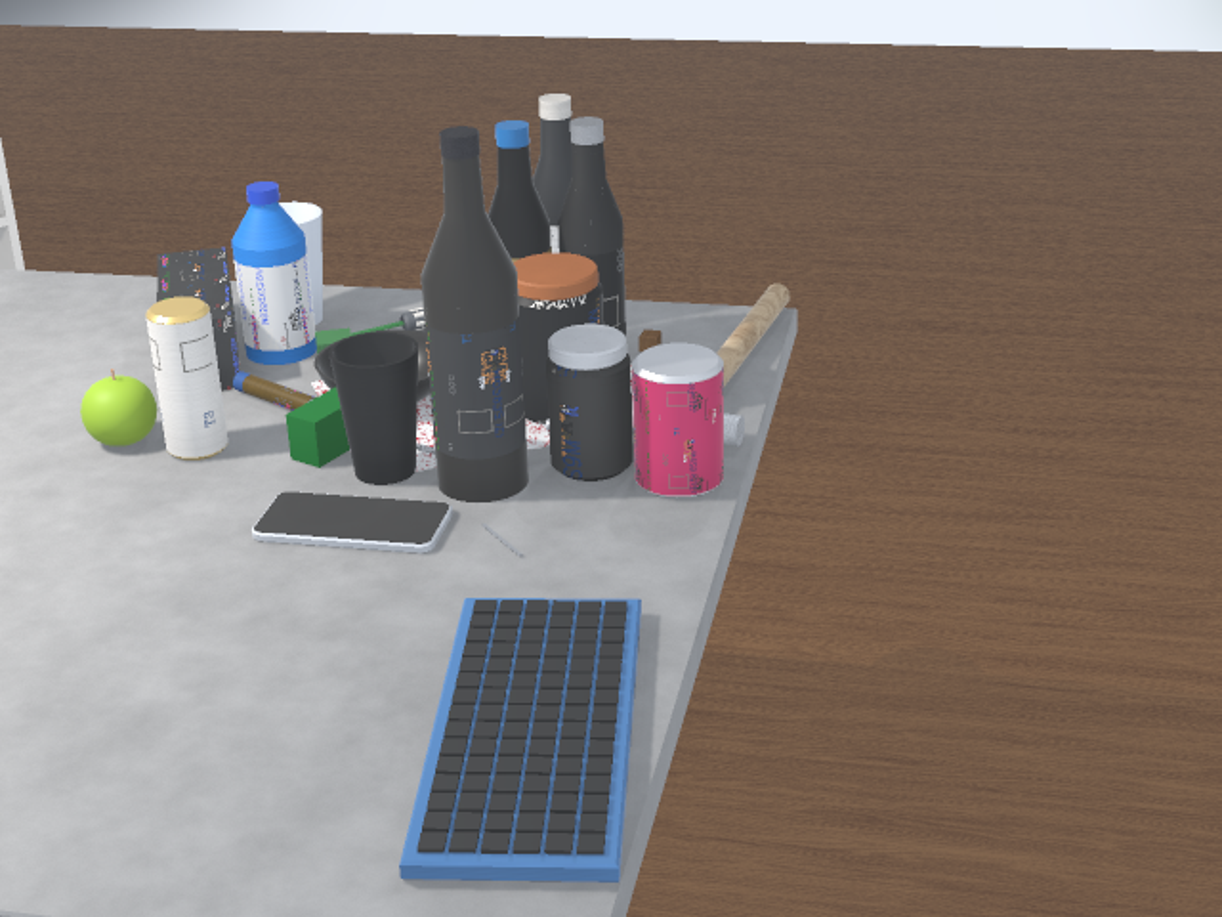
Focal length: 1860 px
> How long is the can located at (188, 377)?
Around 5.5 in, longest side.
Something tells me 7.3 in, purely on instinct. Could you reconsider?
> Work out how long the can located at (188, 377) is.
Probably 5.5 in.
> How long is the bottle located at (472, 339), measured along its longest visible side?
around 12.1 in
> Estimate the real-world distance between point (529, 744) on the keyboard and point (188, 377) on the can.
They're about 21.4 in apart.
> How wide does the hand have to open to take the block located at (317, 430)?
roughly 1.8 in
